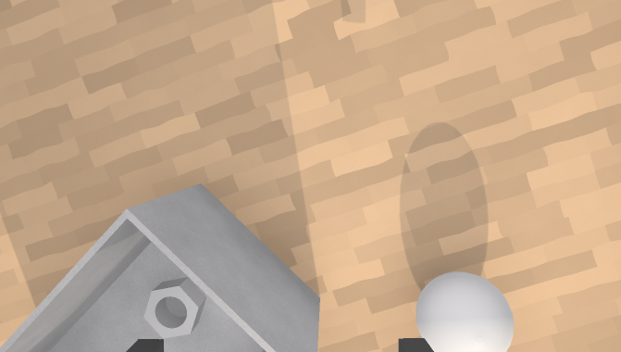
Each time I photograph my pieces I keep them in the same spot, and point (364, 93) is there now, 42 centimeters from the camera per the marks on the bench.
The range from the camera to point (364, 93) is 42 centimeters.
